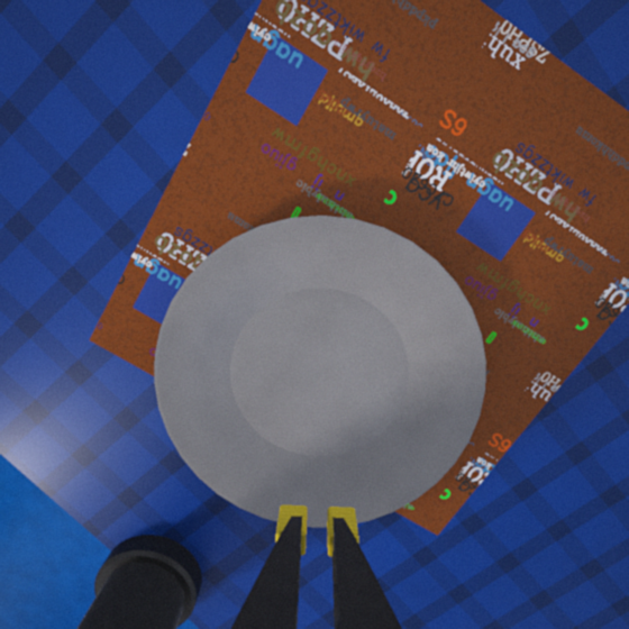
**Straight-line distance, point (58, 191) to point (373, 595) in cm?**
31.9cm

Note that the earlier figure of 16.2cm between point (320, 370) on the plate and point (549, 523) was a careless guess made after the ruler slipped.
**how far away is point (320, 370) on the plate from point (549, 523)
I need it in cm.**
24.7cm

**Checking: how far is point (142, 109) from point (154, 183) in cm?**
5cm

